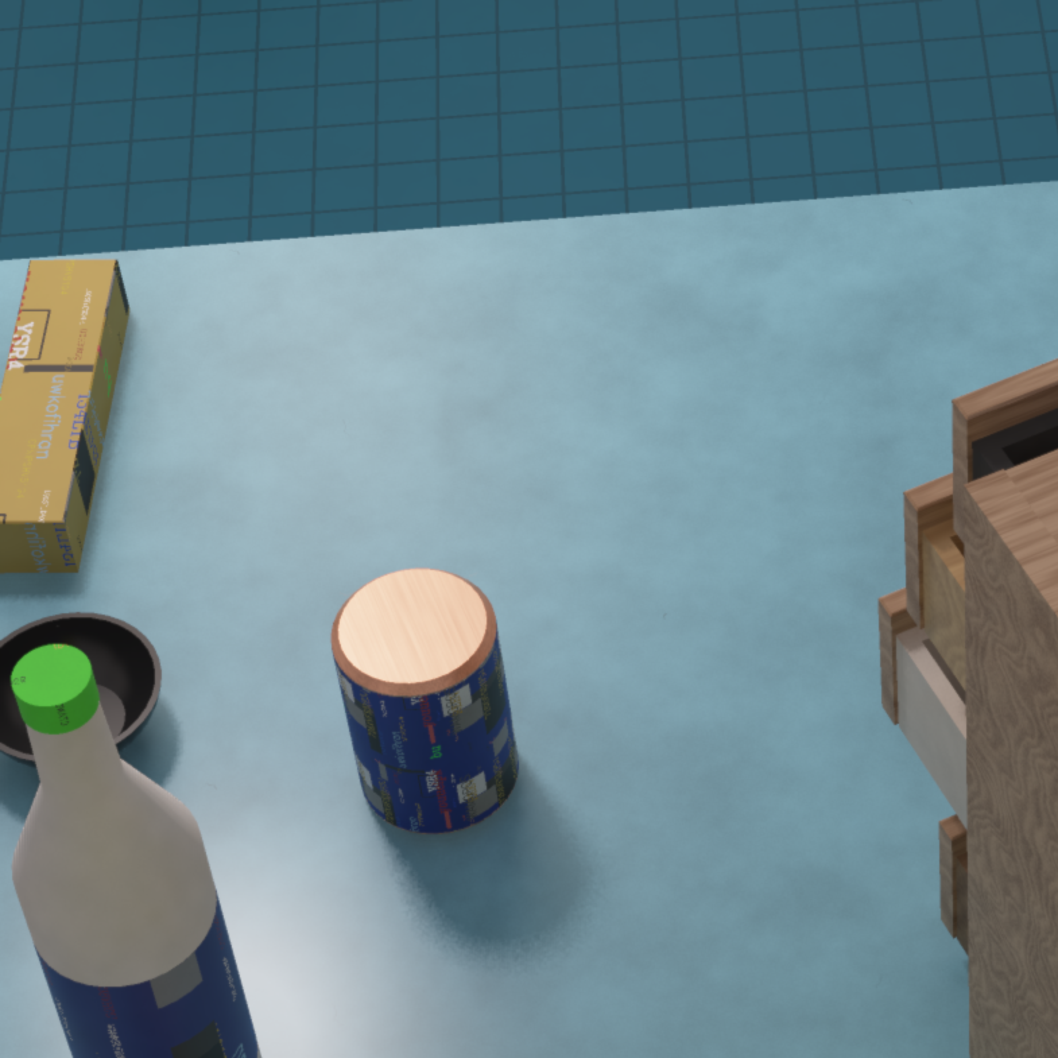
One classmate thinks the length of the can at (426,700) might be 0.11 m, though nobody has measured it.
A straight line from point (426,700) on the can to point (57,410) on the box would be 0.32 m long.
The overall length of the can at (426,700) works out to 0.13 m.
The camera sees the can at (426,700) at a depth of 1.64 m.
